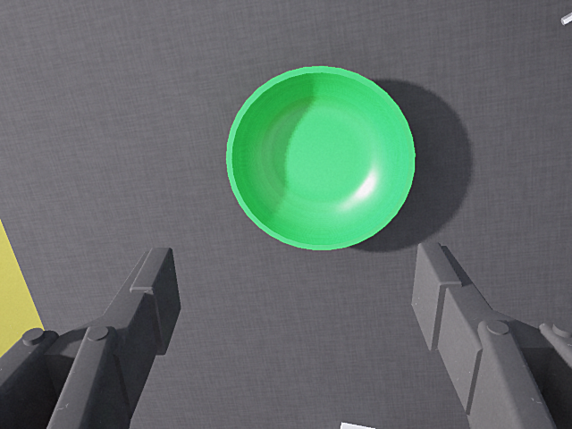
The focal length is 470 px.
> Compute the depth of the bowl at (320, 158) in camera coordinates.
Around 27 cm.
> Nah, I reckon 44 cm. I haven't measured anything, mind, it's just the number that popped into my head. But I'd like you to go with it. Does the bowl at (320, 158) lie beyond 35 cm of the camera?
No.
